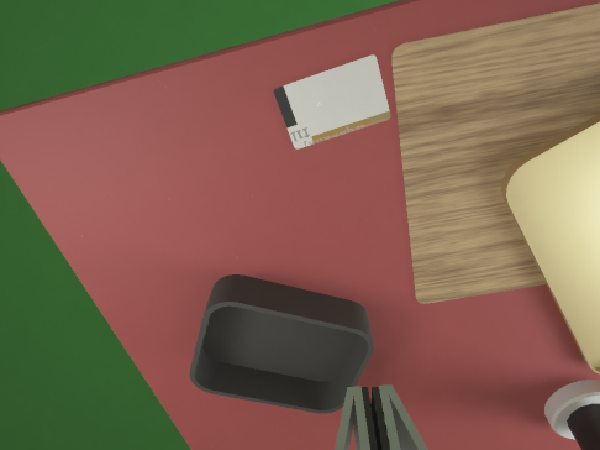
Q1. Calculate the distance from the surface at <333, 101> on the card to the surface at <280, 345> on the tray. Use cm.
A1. 27.6 centimetres

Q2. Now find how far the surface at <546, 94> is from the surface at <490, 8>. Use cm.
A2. 8.7 centimetres

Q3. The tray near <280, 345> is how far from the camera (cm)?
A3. 47.3 centimetres

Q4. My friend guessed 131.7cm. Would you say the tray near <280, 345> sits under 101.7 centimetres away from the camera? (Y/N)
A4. Y

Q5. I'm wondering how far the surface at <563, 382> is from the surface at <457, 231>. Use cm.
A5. 27.5 centimetres

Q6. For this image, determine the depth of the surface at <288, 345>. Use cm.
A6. 47.3 centimetres

